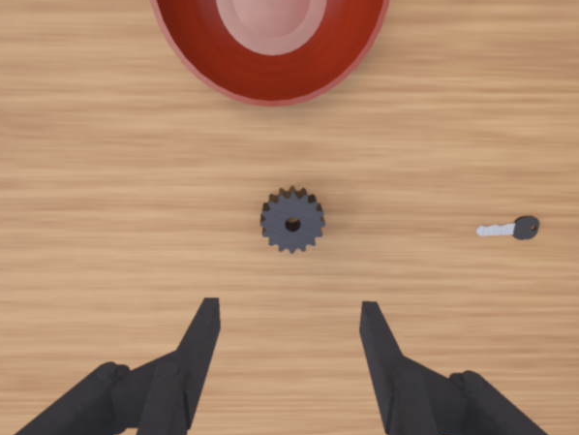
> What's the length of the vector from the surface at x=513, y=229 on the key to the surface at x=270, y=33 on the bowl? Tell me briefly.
Close to 22 centimetres.
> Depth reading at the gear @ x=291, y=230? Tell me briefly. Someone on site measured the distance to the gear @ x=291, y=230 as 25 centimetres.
Using the given value, 25 centimetres.
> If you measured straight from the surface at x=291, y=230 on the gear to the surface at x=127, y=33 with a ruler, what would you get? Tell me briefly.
Straight line: 16 centimetres.
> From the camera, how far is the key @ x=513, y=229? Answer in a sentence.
It's 27 centimetres away.
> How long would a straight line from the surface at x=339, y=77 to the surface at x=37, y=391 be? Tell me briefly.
Straight line: 35 centimetres.
